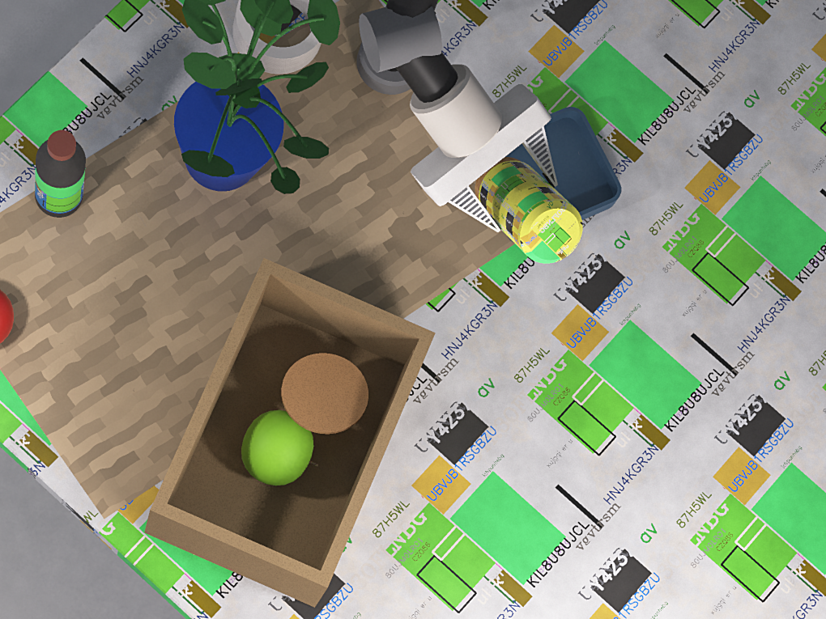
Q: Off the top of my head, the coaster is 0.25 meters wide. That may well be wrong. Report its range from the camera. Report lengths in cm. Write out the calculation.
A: Real size ~ 9.3 cm
Edge pixels: (281, 393), (368, 393)
Size in the image = 368 - 281 = 87 px
Focal length ~ 2630 px
Distance = focal length * real size / size in the image = 2630 * 9.3 / 87 = 281.1 cm
